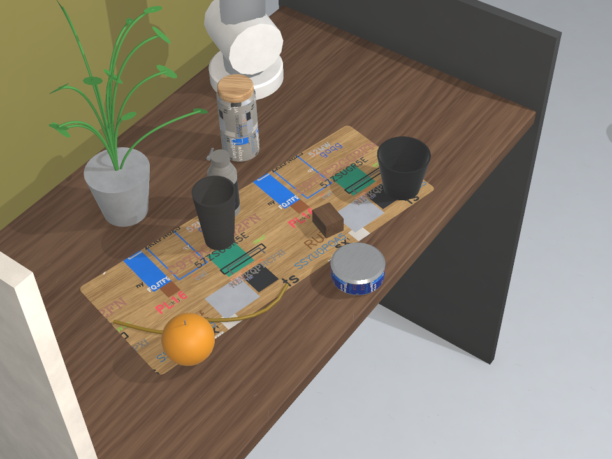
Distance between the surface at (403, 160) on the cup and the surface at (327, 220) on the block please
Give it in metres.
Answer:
About 0.19 m
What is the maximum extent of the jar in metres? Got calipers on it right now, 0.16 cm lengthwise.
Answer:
Roughly 0.16 m. The 0.16 cm figure must have the wrong number or unit.
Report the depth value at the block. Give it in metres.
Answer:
About 1.61 m
